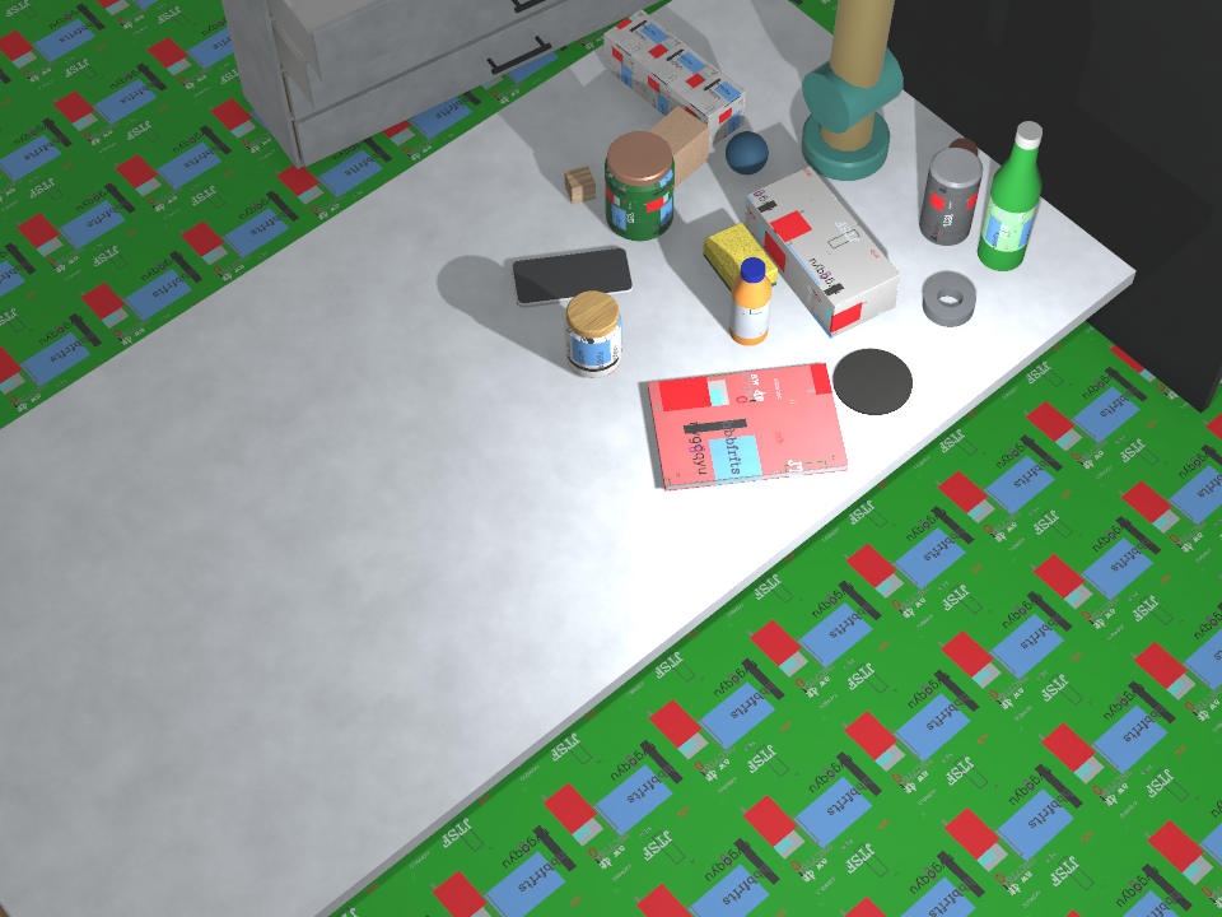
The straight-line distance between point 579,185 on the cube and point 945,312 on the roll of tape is 0.5m.
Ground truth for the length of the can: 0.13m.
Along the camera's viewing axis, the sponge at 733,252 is 2.56m out.
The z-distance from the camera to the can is 2.52m.
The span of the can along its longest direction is 0.13m.
